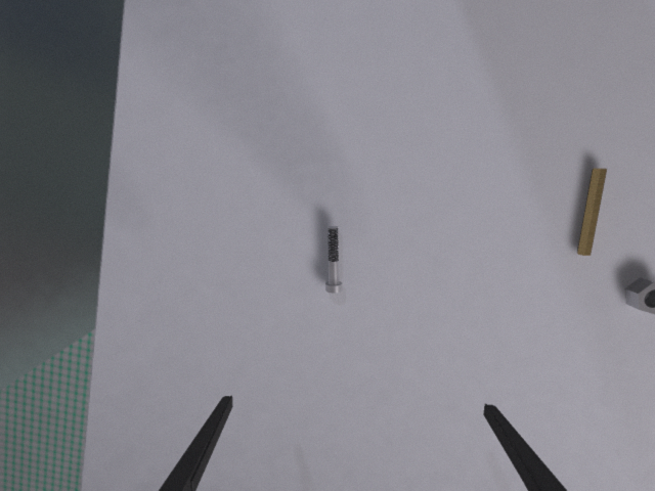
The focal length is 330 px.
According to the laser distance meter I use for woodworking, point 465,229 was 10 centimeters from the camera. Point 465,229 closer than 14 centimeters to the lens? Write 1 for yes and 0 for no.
1
